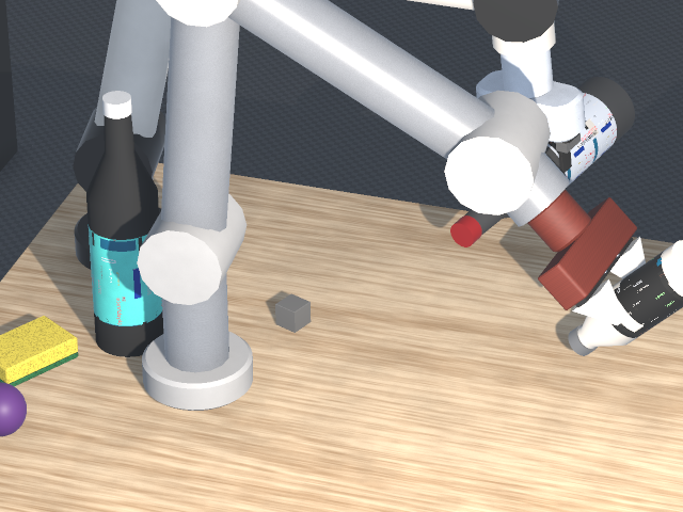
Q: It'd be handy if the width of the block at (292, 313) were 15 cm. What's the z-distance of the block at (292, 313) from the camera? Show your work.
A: True span ≈ 3.8 cm
Edges: (275, 313), (310, 313)
Apparent span = 310 - 275 = 35 px
Focal length ≈ 2730 px
Depth = focal length × true span / apparent span = 2730 × 3.8 / 35 = 296.4 cm
